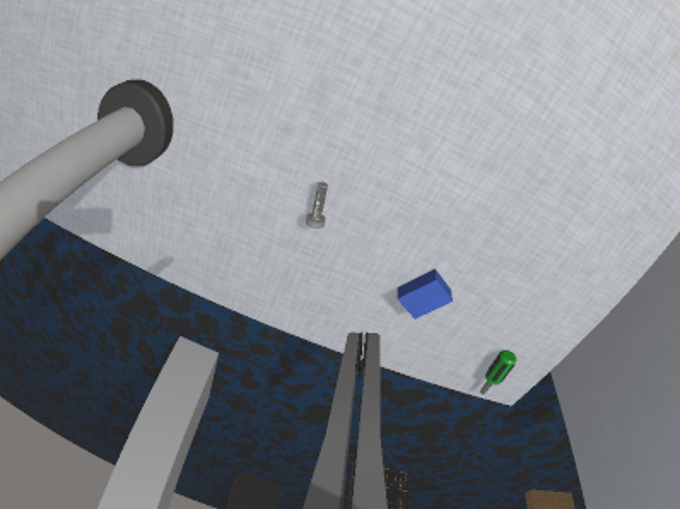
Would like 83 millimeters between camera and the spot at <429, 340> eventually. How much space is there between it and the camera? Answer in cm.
Looks like 48.7 cm.
